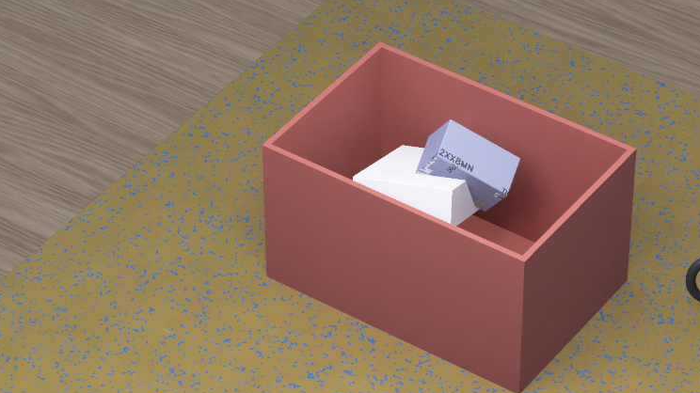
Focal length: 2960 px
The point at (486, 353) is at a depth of 2.83 m.
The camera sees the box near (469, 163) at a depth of 2.86 m.
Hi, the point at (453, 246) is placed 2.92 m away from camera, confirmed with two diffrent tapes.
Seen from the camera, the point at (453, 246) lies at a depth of 2.92 m.
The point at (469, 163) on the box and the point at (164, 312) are 0.36 m apart.
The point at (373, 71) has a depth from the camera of 3.14 m.
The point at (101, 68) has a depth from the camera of 4.55 m.
